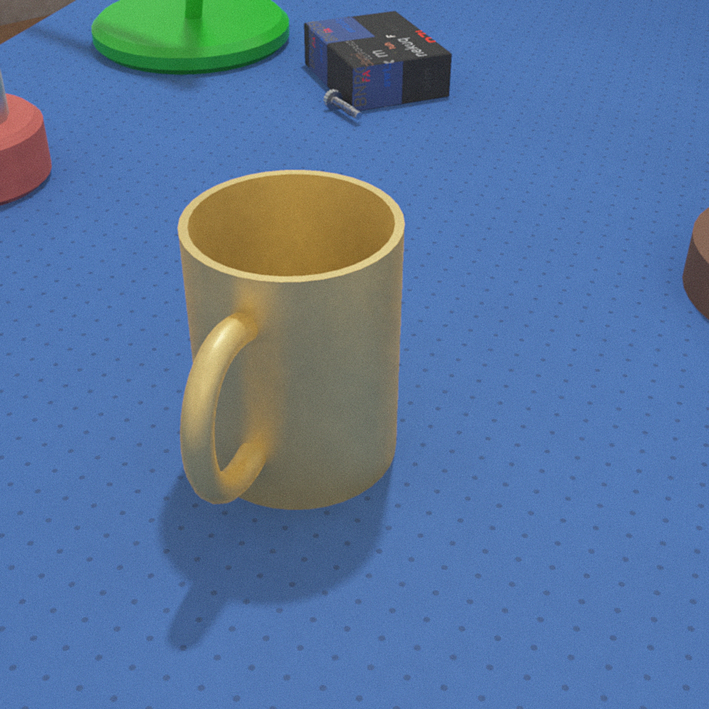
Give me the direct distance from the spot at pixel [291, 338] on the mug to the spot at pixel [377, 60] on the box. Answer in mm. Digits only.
352
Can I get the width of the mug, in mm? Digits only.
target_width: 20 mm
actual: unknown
69
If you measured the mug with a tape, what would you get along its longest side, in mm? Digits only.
117
